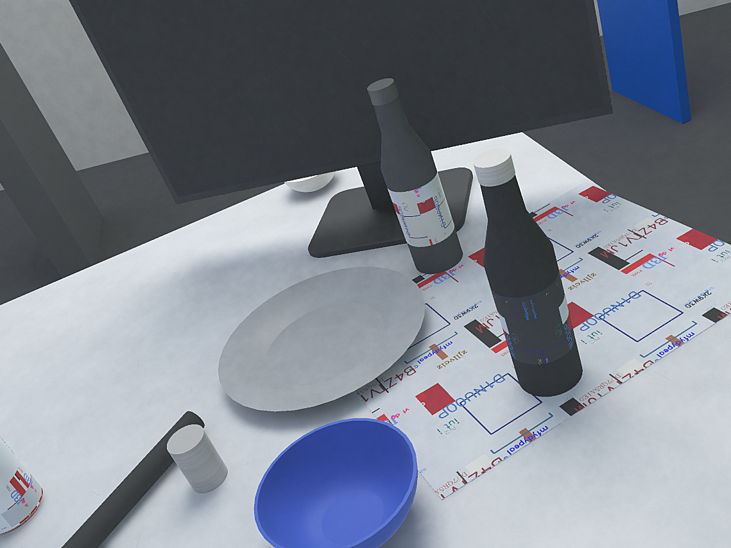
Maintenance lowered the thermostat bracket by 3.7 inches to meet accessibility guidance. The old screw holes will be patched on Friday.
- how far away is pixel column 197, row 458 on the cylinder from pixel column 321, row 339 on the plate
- Around 8.4 inches, point to point.
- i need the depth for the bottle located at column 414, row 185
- The depth is 34.2 inches.
